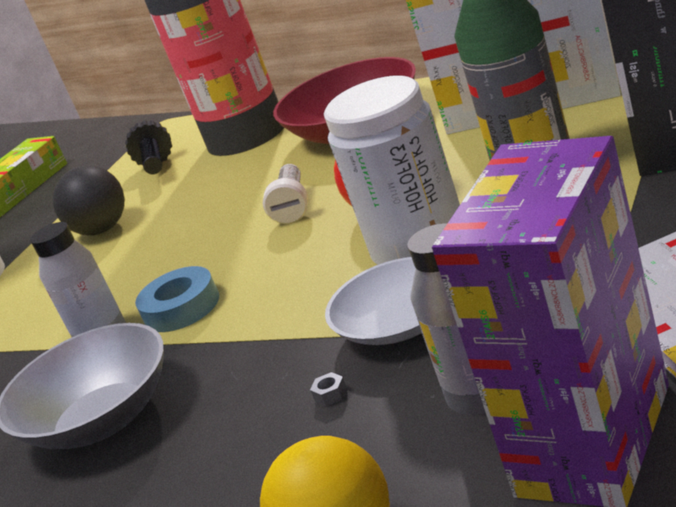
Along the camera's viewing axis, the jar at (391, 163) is 759 mm out.
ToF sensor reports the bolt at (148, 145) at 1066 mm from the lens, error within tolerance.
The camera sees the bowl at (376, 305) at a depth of 731 mm.
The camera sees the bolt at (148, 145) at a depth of 1066 mm.
